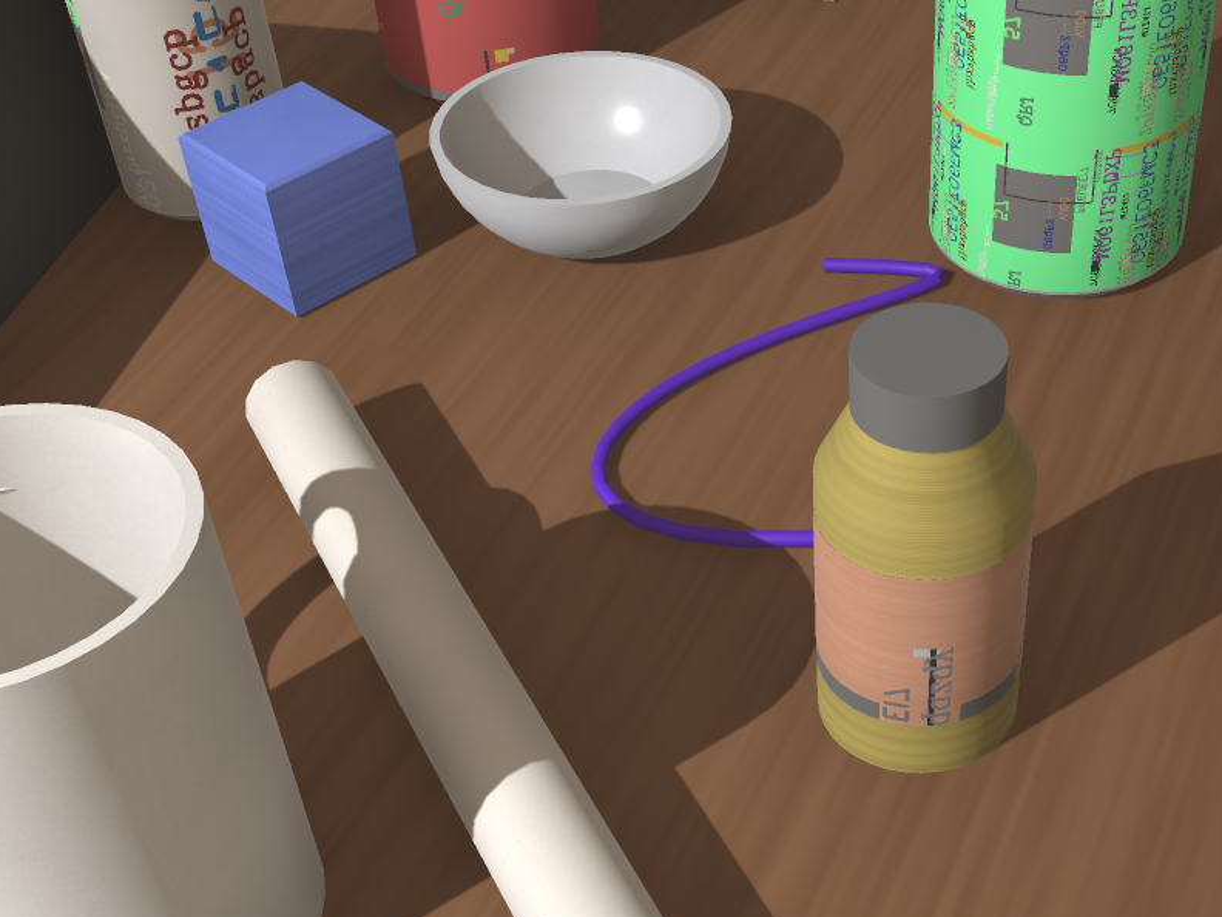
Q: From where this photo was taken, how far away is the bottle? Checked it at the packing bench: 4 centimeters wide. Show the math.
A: Actual size: about 4.0 cm (as stated)
Edges: (813, 538), (1031, 538)
Size in the image = 1031 - 813 = 218 px
Focal length: about 1890 px
Depth = focal length * actual size / size in the image = 1890 * 4.0 / 218 = 34.7 cm
